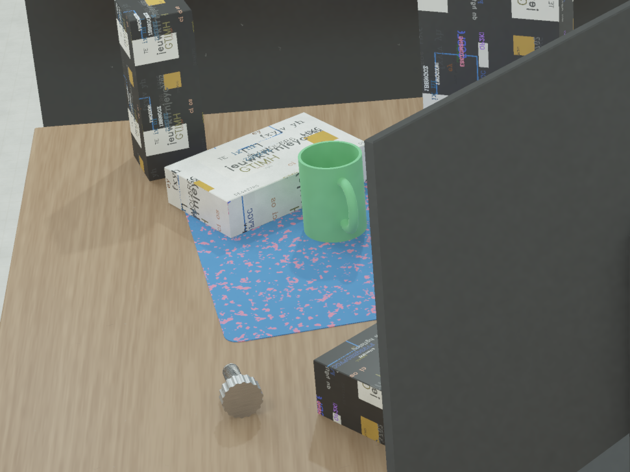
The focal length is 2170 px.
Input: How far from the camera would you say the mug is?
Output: Maybe 2.24m.
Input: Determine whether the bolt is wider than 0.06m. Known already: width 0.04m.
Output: nope
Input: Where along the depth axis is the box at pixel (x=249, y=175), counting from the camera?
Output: It's 2.46m away.
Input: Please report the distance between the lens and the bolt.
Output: 2.09m from the camera.
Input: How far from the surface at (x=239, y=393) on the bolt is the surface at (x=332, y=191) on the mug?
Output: Straight line: 0.36m.
